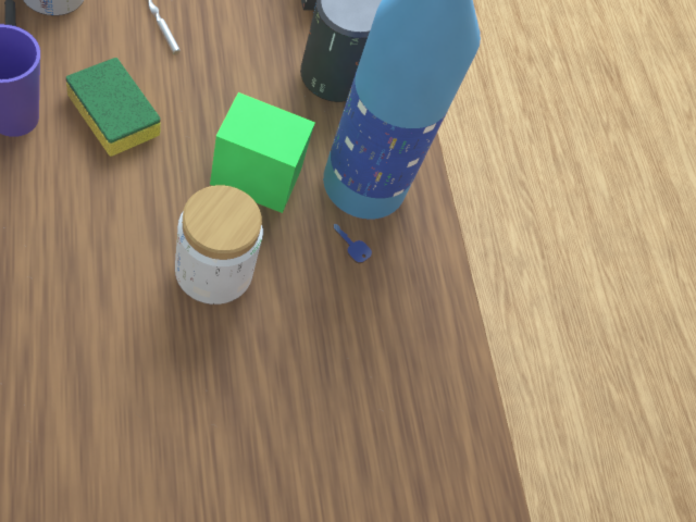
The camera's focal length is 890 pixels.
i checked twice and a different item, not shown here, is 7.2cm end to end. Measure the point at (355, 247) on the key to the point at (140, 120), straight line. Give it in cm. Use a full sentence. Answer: Going straight from the point at (355, 247) on the key to the point at (140, 120) covers 24.2 cm.
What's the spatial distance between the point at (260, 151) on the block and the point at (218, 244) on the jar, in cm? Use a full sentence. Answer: Going straight from the point at (260, 151) on the block to the point at (218, 244) on the jar covers 11.6 cm.
